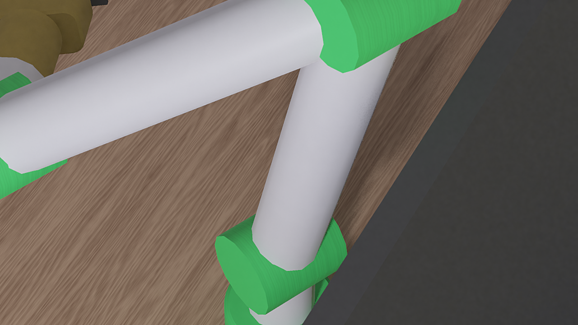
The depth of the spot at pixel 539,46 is 1135 mm.
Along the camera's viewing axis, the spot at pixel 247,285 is 1355 mm out.
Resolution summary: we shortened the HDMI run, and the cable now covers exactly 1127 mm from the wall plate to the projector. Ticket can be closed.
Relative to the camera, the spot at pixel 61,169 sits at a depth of 1550 mm.
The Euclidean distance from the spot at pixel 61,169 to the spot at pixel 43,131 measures 430 mm.
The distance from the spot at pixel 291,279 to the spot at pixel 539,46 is 305 mm.
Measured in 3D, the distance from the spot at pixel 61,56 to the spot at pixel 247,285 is 380 mm.
